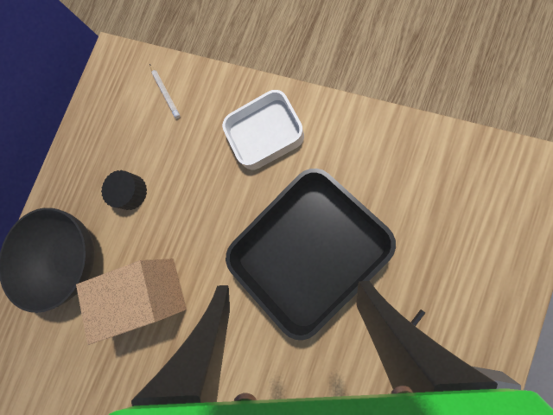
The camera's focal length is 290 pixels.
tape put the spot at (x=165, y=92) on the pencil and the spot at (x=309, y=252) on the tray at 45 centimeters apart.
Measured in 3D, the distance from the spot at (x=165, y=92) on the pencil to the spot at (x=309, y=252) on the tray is 45 centimeters.
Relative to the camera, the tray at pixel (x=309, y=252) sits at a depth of 52.6 centimeters.
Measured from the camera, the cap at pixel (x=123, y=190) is 57.8 centimeters away.
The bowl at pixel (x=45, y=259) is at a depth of 62.3 centimeters.
